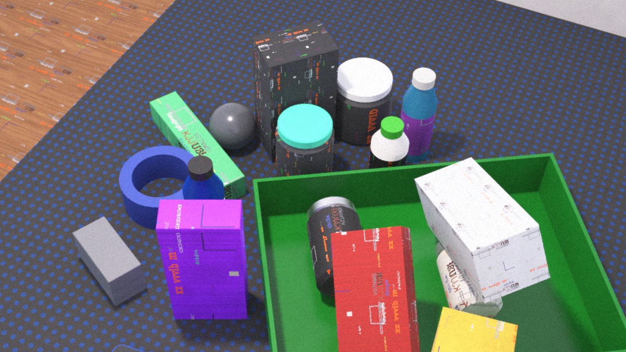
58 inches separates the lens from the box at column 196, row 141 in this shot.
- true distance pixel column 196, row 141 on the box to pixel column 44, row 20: 76.6 inches.
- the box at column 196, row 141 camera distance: 58 inches.
